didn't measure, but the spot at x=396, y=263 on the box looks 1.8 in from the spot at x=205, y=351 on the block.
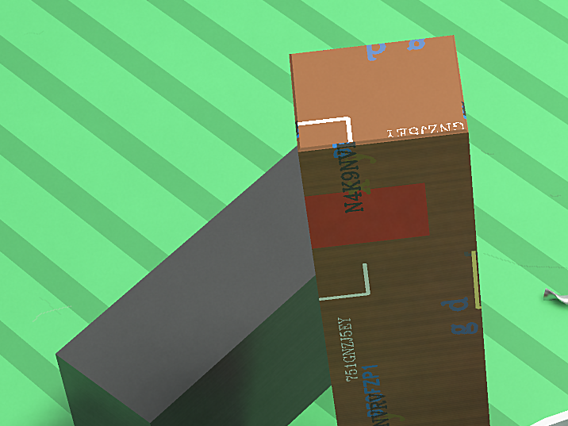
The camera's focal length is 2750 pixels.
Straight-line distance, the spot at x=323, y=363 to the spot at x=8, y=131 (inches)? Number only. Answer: 7.3
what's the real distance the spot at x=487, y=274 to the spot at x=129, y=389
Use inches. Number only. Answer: 6.4
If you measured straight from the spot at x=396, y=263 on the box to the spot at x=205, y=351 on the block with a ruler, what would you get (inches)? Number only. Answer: 4.5
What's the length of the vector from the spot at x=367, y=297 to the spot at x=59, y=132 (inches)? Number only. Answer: 10.7
